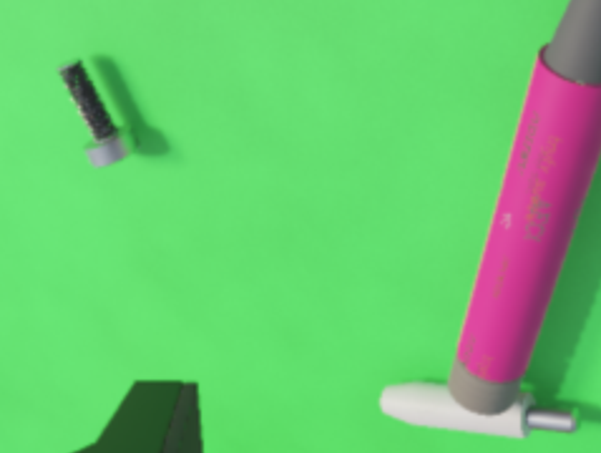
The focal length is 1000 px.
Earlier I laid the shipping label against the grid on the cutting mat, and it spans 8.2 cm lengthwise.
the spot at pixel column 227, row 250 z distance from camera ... 23.1 cm.
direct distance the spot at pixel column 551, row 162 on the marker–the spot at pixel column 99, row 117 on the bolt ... 10.1 cm.
